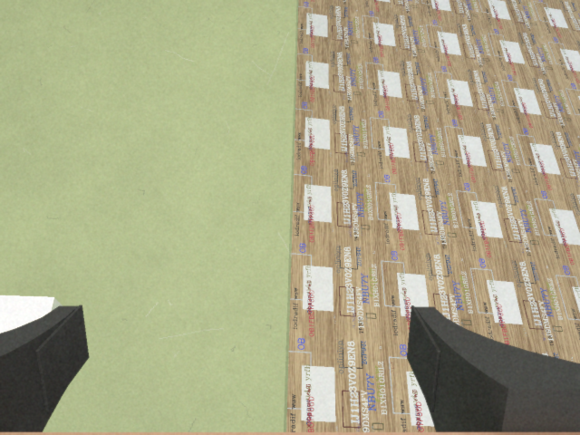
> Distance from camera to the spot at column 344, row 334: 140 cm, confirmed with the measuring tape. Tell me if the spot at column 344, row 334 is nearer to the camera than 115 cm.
no
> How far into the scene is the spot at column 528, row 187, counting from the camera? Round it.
179 cm
